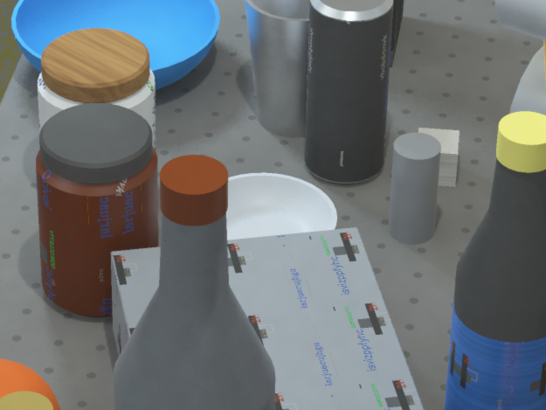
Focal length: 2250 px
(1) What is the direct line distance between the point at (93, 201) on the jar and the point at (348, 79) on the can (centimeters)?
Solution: 21 cm
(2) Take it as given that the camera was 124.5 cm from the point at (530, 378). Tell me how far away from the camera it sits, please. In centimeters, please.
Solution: 124.5 cm
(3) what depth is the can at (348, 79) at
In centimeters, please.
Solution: 148.9 cm
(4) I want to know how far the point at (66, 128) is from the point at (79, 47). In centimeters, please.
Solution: 11.1 cm
